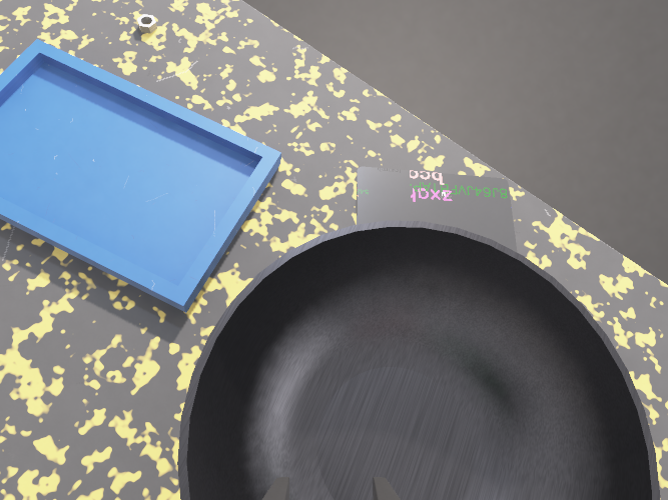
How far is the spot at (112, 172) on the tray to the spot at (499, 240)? 20.5 centimetres
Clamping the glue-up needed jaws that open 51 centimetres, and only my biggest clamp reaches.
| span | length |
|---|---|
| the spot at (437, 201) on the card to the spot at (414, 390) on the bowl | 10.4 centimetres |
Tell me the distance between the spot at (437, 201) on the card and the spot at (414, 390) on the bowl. 10.4 centimetres
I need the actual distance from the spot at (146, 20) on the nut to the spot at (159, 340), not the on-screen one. 19.6 centimetres
